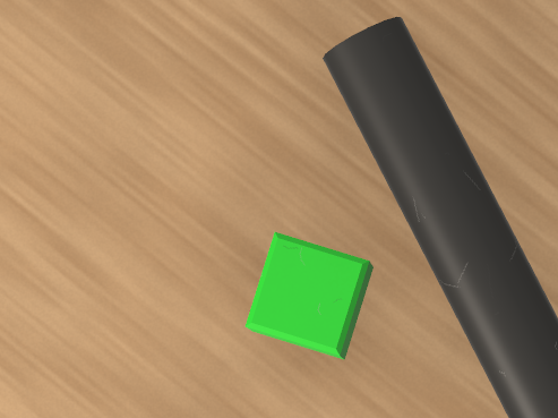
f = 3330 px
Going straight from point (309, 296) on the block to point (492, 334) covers 5.2 cm.
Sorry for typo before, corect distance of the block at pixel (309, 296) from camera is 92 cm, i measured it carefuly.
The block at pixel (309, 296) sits 92 cm from the camera.
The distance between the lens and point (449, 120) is 93 cm.
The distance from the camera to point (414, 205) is 92.6 cm.
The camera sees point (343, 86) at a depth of 93.3 cm.
